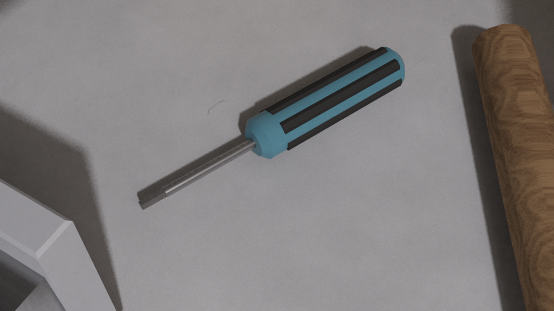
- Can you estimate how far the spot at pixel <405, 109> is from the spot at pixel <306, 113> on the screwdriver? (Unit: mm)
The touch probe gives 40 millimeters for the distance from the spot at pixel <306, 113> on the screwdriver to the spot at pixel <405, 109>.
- 40 millimeters
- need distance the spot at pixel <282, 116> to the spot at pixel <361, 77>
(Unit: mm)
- 31 millimeters
